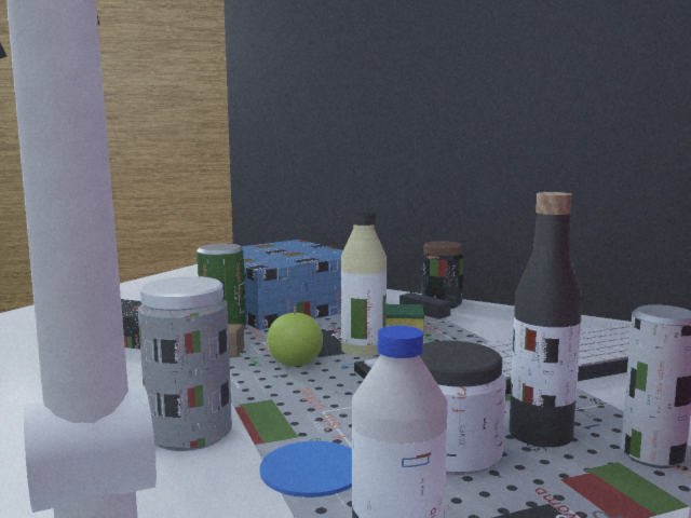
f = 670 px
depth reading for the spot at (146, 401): 0.378m
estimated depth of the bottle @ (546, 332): 0.6m
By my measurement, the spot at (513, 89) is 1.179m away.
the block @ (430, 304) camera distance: 1.041m
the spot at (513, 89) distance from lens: 1.179m
